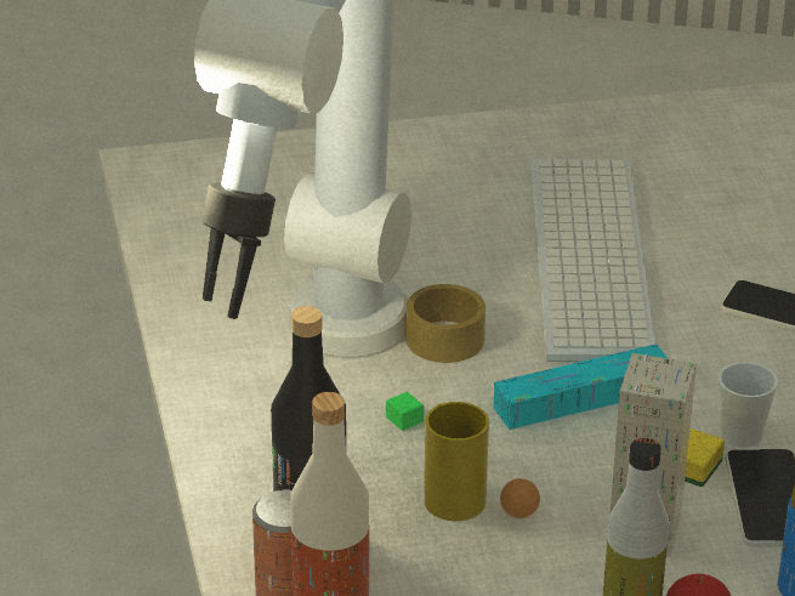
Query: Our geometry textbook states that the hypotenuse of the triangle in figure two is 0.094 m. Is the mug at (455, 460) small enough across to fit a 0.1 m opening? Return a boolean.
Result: True
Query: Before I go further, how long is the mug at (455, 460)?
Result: 0.13 m.
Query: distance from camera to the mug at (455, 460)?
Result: 2.58 m.
